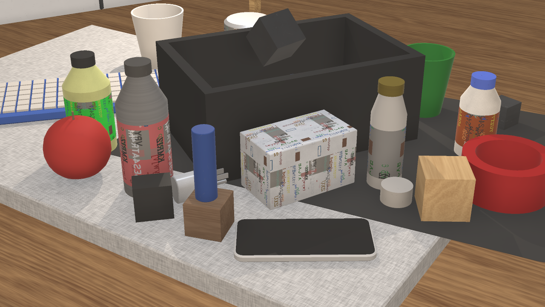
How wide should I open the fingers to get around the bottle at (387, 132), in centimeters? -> 4.1 cm
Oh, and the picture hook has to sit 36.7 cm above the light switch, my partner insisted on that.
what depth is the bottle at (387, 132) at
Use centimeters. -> 85.1 cm
